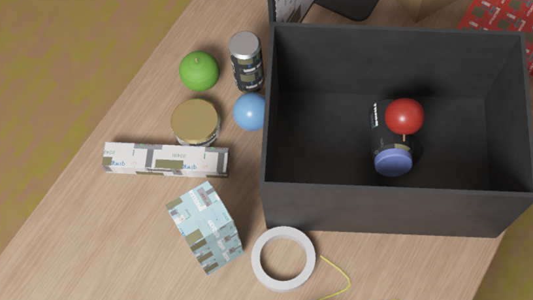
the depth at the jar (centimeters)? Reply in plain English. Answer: The camera sees the jar at a depth of 106.4 cm.
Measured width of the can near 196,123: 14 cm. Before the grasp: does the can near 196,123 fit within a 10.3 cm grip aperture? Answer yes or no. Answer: No
